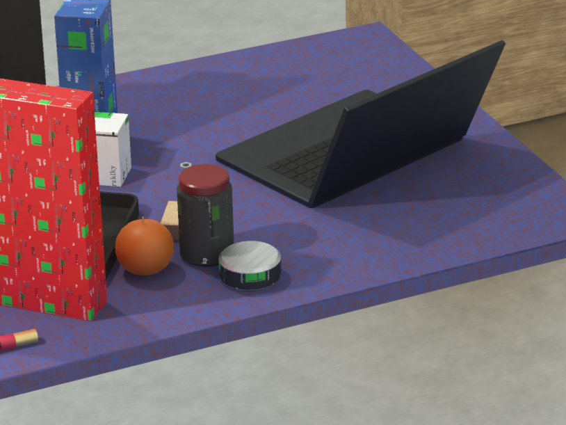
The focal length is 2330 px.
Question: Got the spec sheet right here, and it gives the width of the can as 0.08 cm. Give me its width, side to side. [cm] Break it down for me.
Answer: 0.08 cm can't be right, so I'll go by the picture.
Depth ~ 315.3 cm
Edge pixels: (219, 267), (280, 264)
Span in pixels = sqrt((280 - 219)**2 + (267 - 264)**2) = 61 px
Actual span = depth * span in pixels / focal length = 315.3 * 61 / 2330 = 8.3 cm
